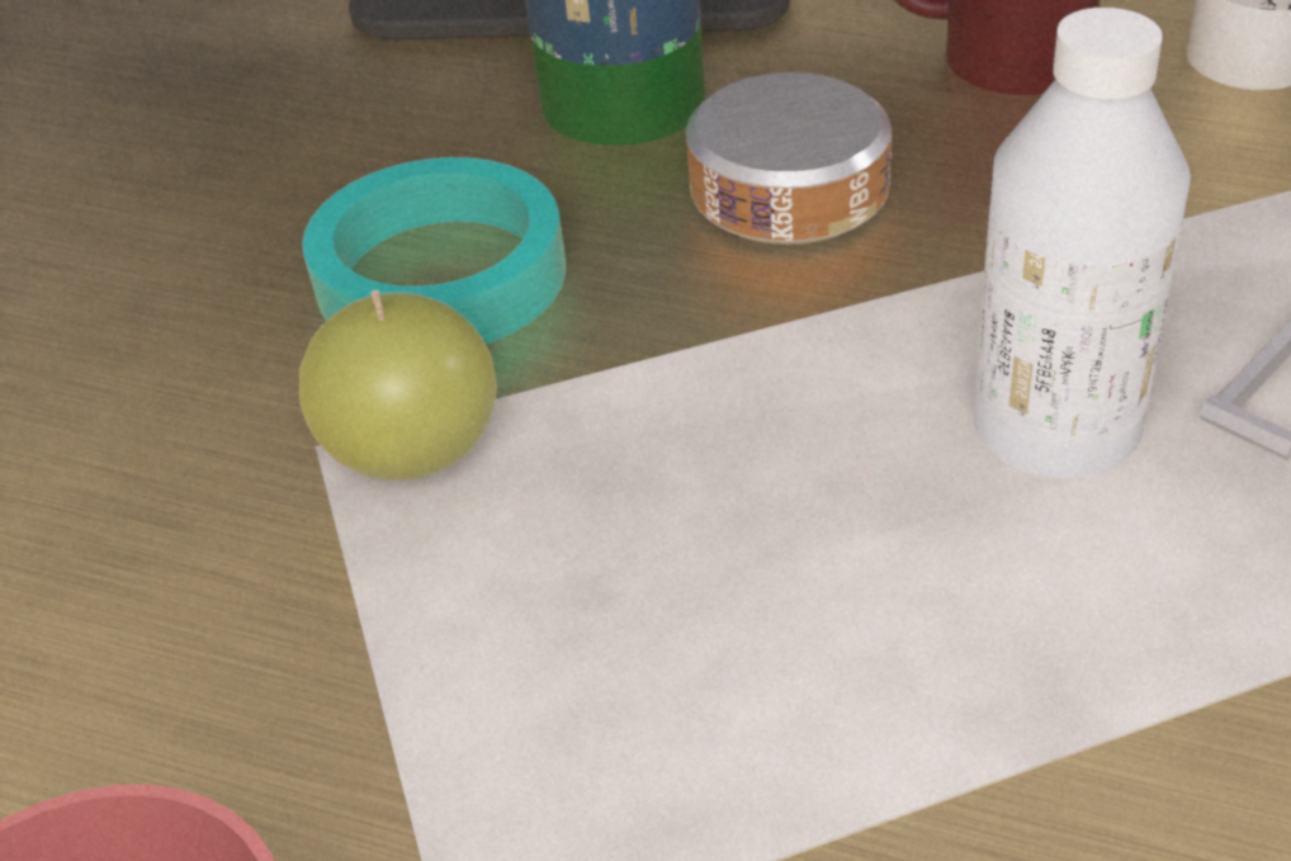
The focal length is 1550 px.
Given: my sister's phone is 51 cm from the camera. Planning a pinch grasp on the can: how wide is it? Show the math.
Depth ~ 62.7 cm
Edge pixels: (687, 158), (889, 158)
Apparent span = 889 - 687 = 202 px
Actual span = depth * apparent span / focal length = 62.7 * 202 / 1550 = 8.2 cm
